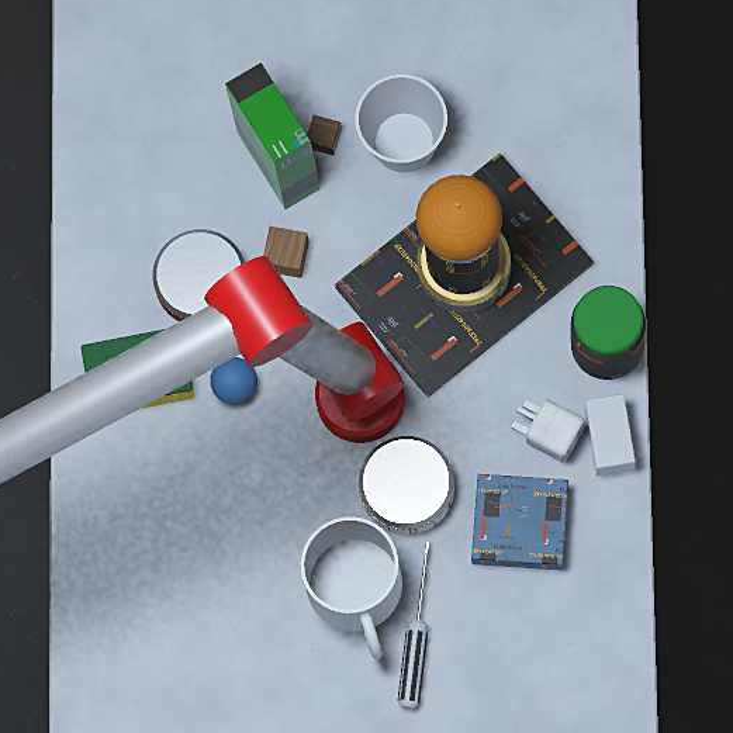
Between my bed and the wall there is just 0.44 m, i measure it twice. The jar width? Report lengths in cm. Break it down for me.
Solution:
Distance from the camera: about 419.2 cm
Endpoints: (571, 332), (645, 332)
Span in pixels = 645 - 571 = 74 px
Focal length: about 4720 px
Physical span = distance from the camera * span in pixels / focal length = 419.2 * 74 / 4720 = 6.6 cm
